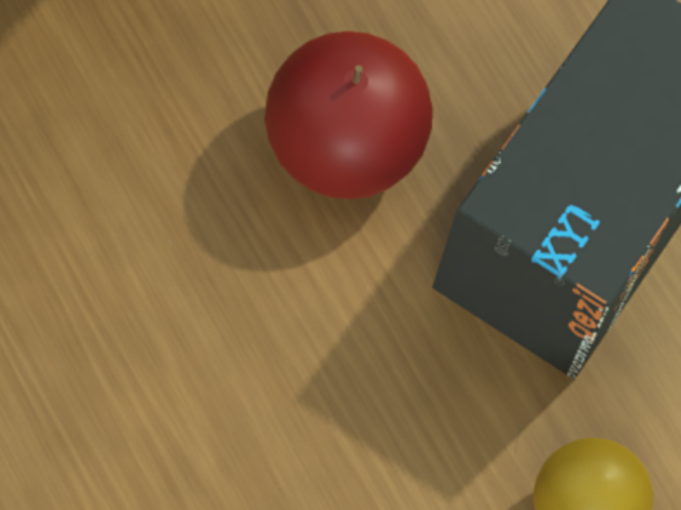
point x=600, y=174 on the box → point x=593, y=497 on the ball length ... 115 mm
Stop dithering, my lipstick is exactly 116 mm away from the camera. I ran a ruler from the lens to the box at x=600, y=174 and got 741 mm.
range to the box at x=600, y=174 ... 741 mm
